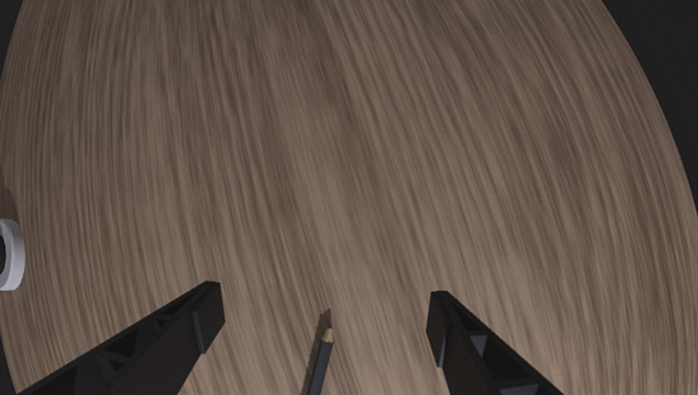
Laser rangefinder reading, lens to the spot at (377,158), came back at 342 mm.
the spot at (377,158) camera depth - 342 mm
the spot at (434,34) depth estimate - 360 mm
